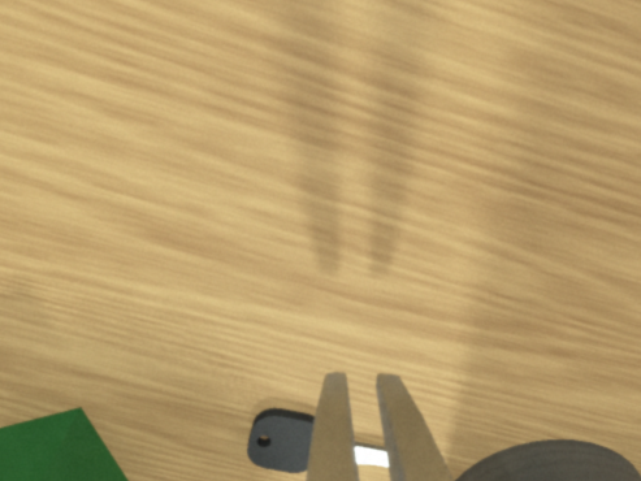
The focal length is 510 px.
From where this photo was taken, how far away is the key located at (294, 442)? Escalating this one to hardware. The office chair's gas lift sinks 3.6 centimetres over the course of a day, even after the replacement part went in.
Seen from the camera, the key located at (294, 442) lies at a depth of 13.5 centimetres.

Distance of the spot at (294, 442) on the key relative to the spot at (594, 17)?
The 3D distance between the spot at (294, 442) on the key and the spot at (594, 17) comes to 11.8 centimetres.

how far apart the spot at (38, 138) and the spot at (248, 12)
The segment joining the spot at (38, 138) and the spot at (248, 12) has a length of 5 centimetres.

